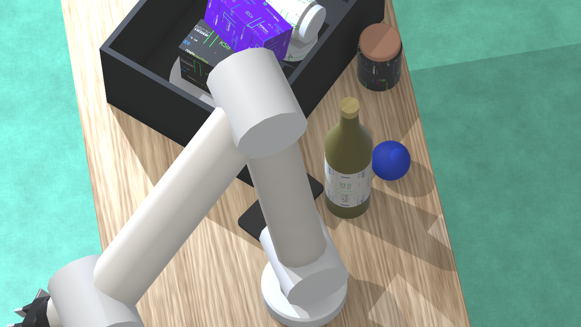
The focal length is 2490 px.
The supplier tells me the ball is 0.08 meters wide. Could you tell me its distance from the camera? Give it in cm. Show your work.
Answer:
True size = 8.0 cm (as stated)
Edge pixels: (372, 160), (410, 161)
Size in the image = sqrt((410 - 372)**2 + (161 - 160)**2) = 38 px
Depth = focal length * true size / size in the image = 2490 * 8.0 / 38 = 524.2 cm
